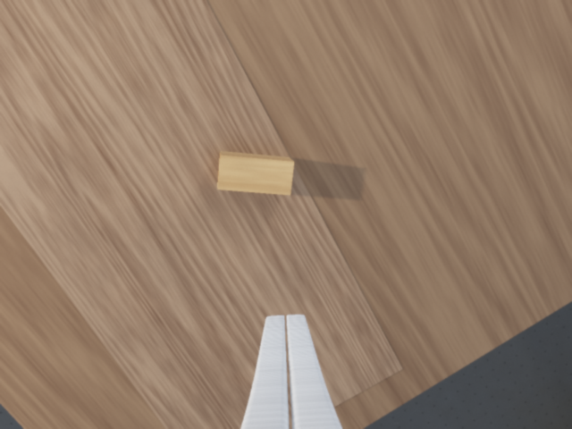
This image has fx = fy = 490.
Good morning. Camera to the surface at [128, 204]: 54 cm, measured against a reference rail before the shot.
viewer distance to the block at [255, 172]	51 cm.
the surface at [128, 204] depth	54 cm.
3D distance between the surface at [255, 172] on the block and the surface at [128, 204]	15 cm.
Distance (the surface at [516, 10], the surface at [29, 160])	55 cm.
